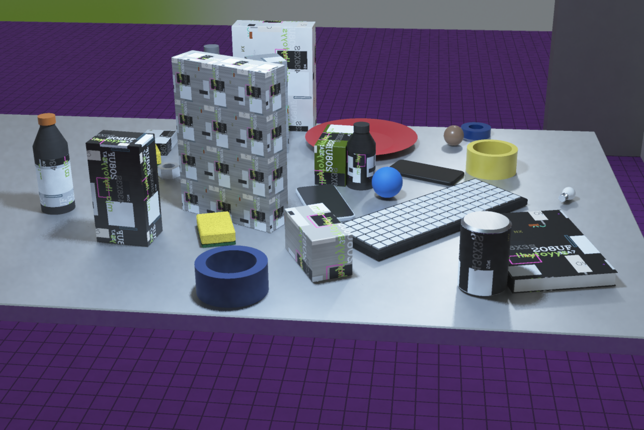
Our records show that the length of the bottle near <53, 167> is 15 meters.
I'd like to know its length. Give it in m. I think there's been a mix-up: it looks like 0.18 meters, not 15 meters.
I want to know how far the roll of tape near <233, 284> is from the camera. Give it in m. It's roughly 1.34 meters from the lens.
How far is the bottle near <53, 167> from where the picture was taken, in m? About 1.63 meters.
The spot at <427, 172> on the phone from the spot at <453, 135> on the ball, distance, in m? They're about 0.17 meters apart.
